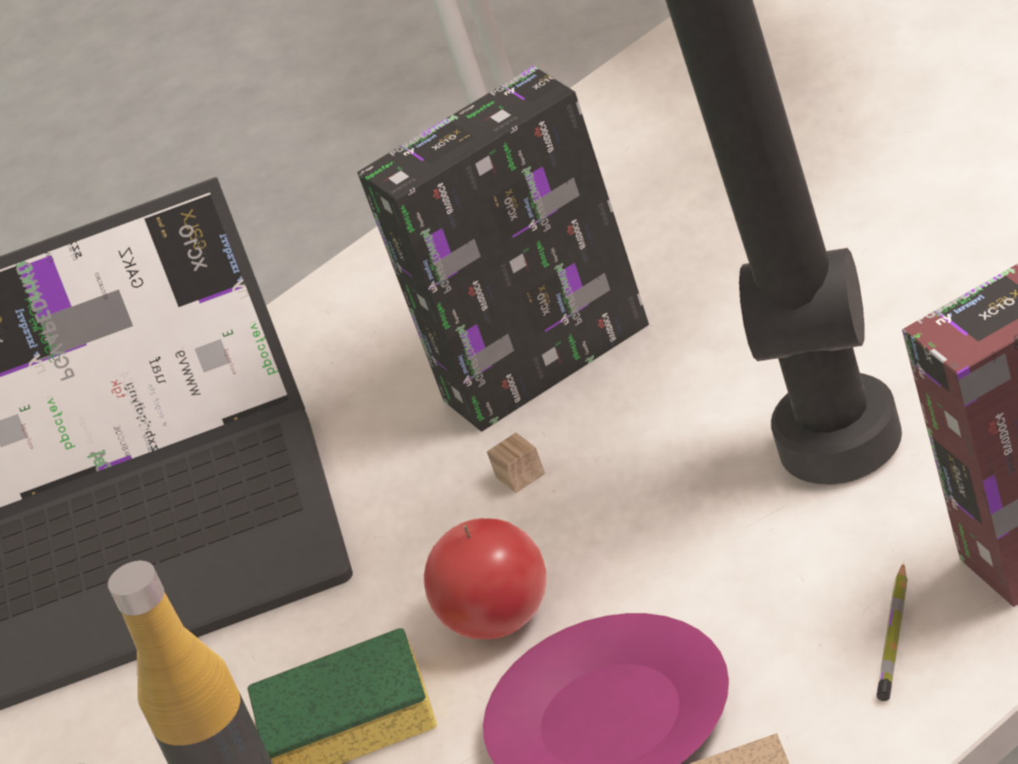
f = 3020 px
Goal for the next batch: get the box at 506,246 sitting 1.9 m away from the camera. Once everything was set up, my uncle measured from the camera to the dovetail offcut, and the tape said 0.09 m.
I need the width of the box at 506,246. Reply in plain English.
Around 0.16 m across.
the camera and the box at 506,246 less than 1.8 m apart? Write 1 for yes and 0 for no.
0
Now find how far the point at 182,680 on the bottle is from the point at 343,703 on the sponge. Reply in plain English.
Straight line: 0.17 m.
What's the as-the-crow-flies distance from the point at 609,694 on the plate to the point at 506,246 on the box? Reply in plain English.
Roughly 0.37 m.
